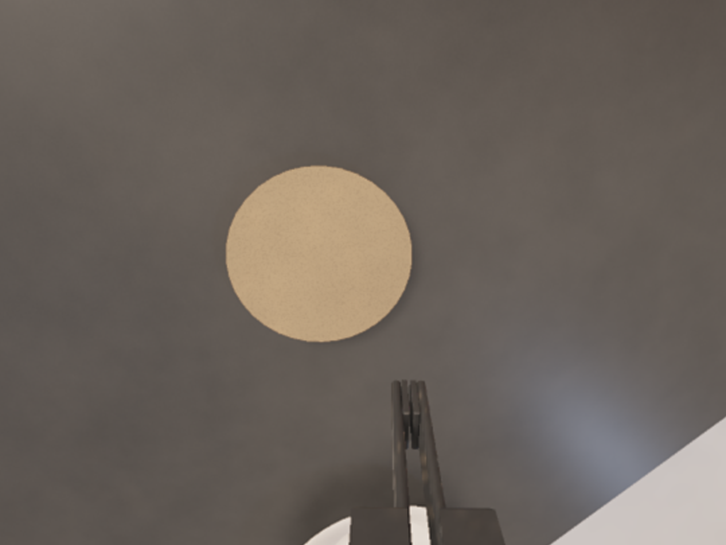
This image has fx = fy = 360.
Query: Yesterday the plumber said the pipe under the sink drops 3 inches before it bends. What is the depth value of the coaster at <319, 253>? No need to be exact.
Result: 7 inches
